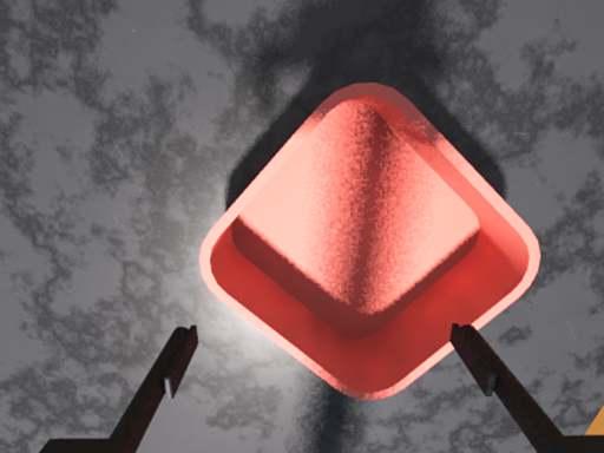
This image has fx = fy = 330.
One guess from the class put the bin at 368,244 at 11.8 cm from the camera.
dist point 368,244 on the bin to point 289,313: 9.7 cm
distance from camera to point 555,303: 33 cm
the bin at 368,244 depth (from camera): 31.2 cm
